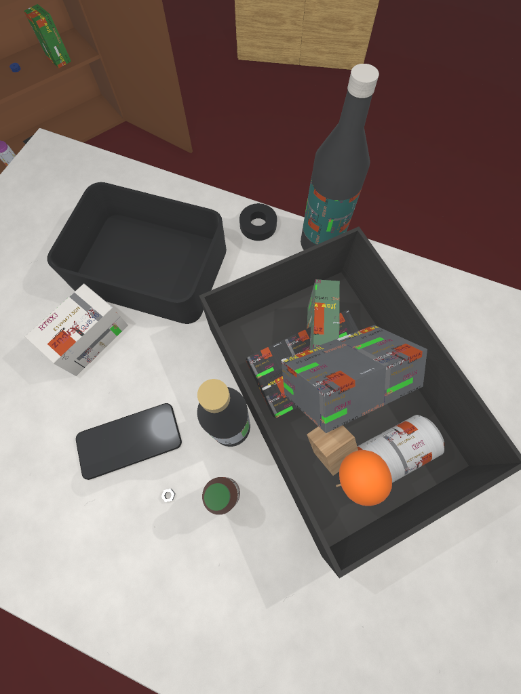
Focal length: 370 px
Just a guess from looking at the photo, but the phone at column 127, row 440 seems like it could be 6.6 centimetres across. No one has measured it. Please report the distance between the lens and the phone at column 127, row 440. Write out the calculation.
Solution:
Real size ≈ 7.1 cm
Endpoints: (119, 419), (134, 463)
Size in pixels = √((134 - 119)² + (463 - 419)²) = 46 px
Depth = focal length × real size / size in pixels = 370 × 7.1 / 46 = 57.1 cm
